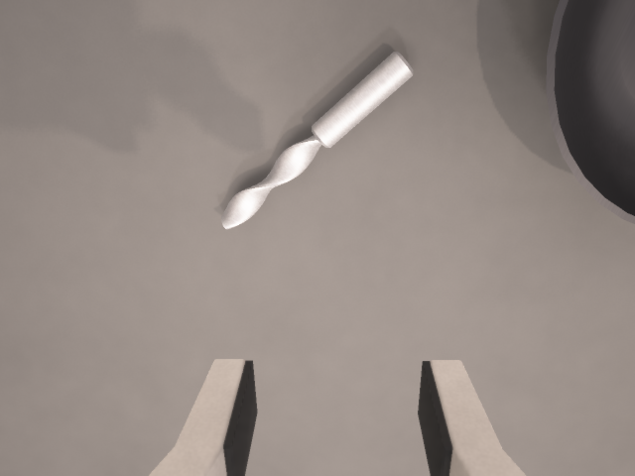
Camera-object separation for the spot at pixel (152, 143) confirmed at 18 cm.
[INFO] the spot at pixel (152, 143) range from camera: 18 cm
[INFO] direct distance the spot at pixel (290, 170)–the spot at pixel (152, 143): 5 cm
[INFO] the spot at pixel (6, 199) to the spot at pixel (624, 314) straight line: 25 cm
